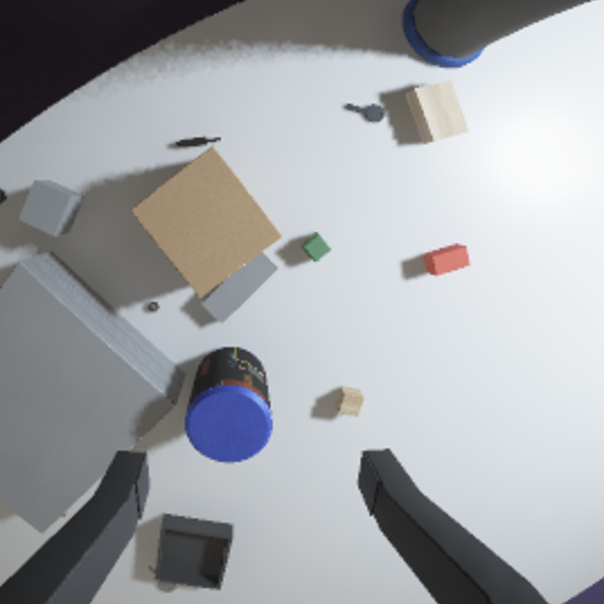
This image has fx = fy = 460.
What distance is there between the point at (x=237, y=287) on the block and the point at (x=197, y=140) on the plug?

6in

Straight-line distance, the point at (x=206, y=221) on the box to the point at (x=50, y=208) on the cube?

6in

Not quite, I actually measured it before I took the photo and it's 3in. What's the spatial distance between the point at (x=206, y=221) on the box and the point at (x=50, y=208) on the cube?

3in

